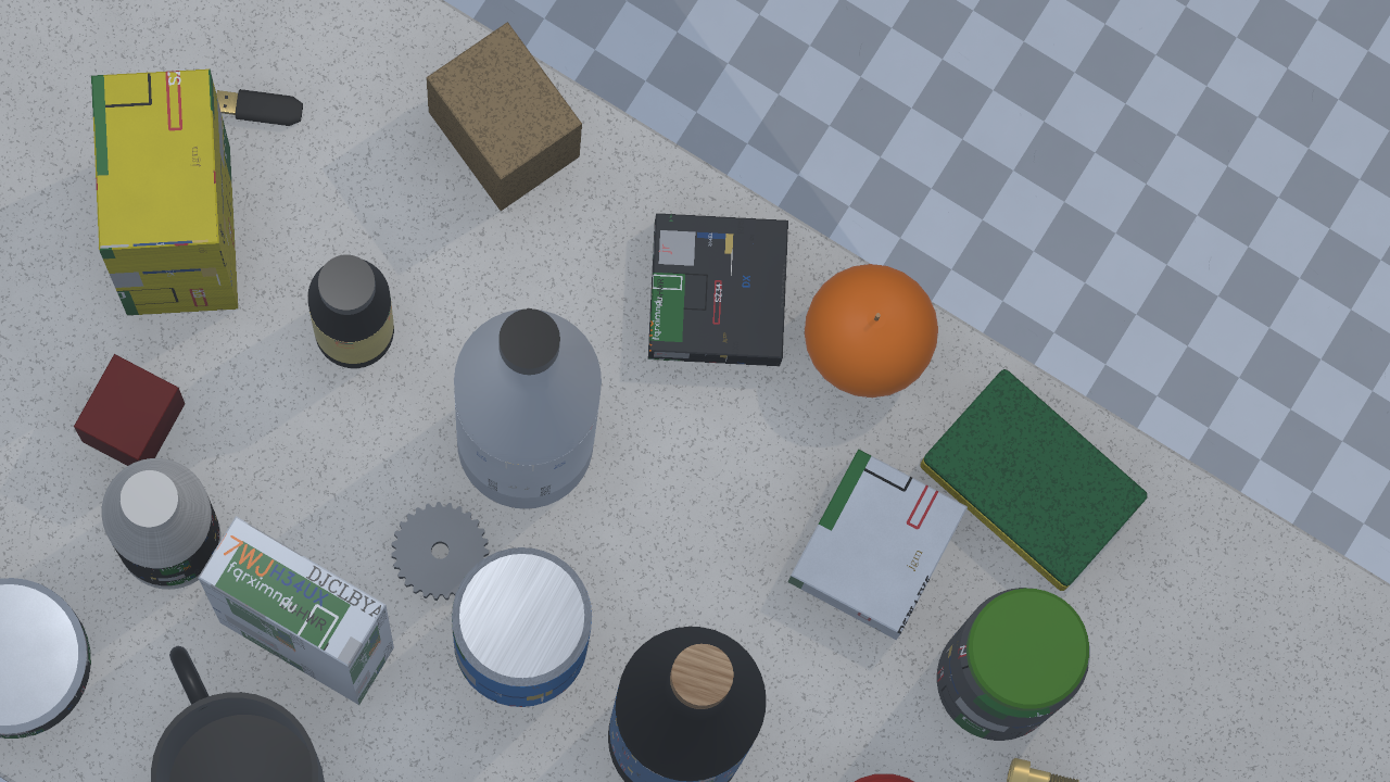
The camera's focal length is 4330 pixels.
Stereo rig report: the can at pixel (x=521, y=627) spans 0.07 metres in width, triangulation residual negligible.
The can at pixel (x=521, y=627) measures 0.07 metres across.
